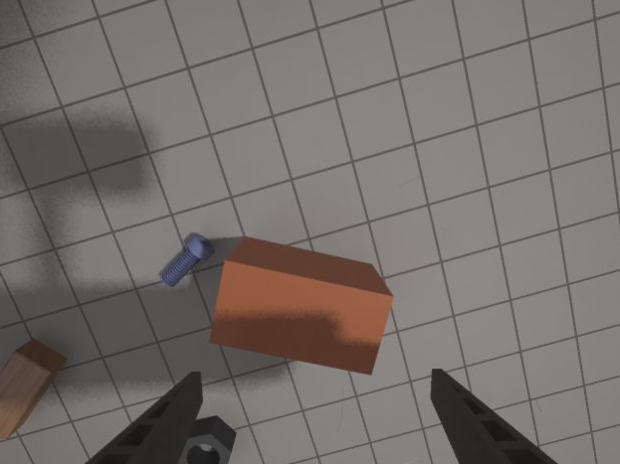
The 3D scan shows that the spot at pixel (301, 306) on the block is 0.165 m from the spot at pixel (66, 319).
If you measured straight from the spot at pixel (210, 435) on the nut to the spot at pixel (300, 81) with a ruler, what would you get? I get 0.225 m.
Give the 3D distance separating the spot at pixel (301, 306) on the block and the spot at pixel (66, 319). You said it's 0.165 m.
